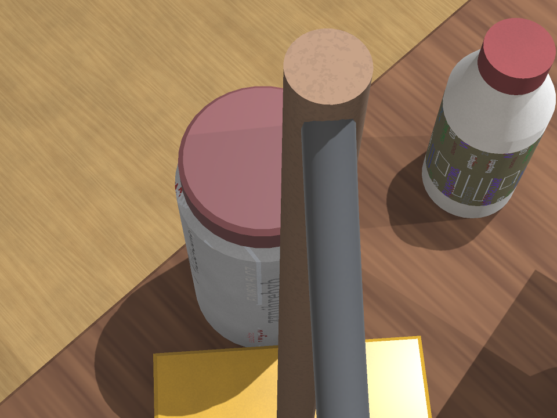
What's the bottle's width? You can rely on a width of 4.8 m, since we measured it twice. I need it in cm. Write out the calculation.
4.8 m can't be right, so I'll go by the picture.
Distance from the camera: about 44.6 cm
Opposite edges: (443, 94), (539, 140)
Apparent span = sqrt((539 - 443)^2 + (140 - 94)^2) = 106 px
Focal length: about 1000 px
Actual span = distance from the camera * apparent span / focal length = 44.6 * 106 / 1000 = 4.7 cm
